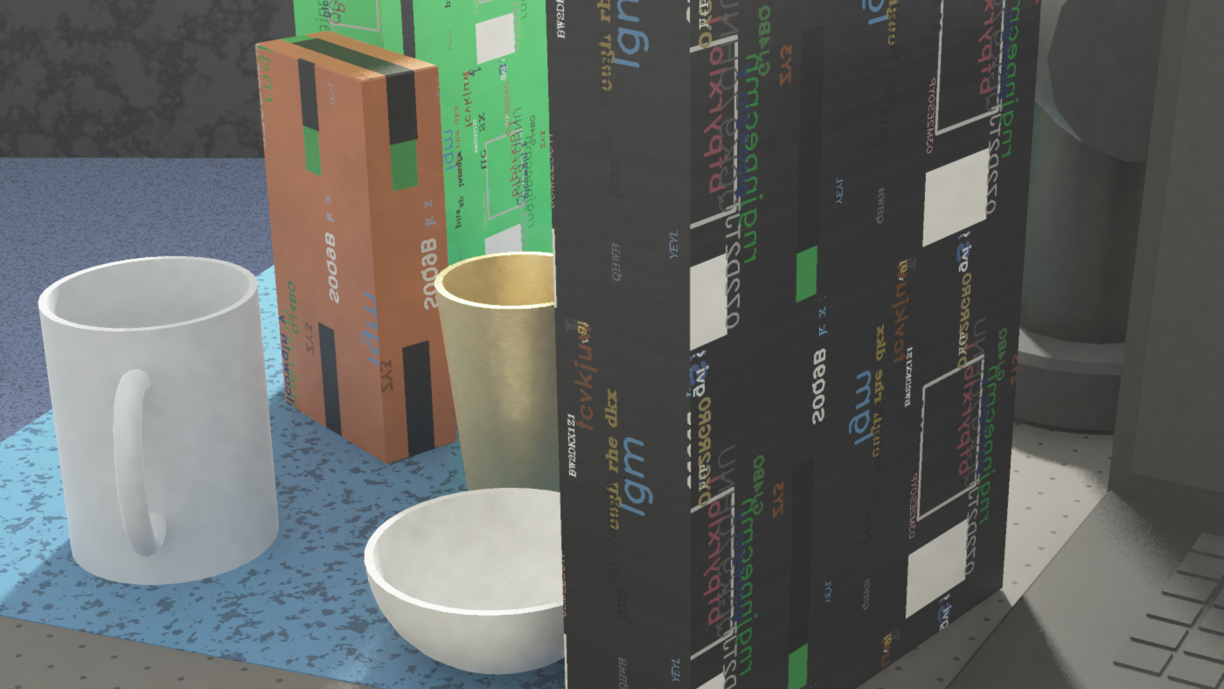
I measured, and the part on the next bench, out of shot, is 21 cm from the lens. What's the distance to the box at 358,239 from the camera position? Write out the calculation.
Real span: about 18.7 cm
Opposite edges: (345, 36), (381, 460)
Span in the image = sqrt((381 - 345)^2 + (460 - 36)^2) = 426 px
Focal length: about 1960 px
Depth = focal length * real span / span in the image = 1960 * 18.7 / 426 = 86.0 cm
